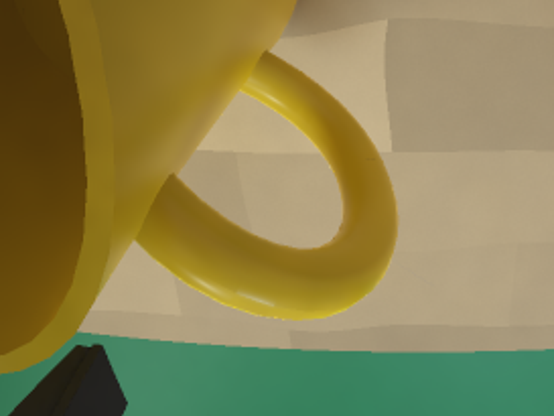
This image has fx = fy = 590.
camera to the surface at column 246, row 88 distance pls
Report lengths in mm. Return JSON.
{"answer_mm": 118}

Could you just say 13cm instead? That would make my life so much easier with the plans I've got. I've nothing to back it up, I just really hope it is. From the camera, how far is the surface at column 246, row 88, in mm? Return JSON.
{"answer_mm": 118}

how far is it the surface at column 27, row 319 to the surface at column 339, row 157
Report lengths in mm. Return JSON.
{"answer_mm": 64}

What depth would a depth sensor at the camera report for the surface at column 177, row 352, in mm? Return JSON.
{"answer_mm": 211}

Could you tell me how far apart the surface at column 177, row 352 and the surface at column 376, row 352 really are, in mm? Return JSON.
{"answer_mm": 72}

